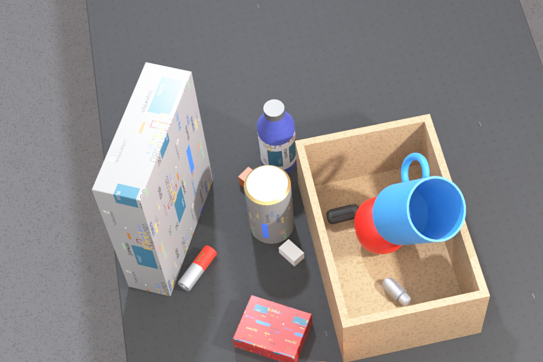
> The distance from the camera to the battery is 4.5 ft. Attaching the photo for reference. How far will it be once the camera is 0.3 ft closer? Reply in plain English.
That would be 4.2 ft.
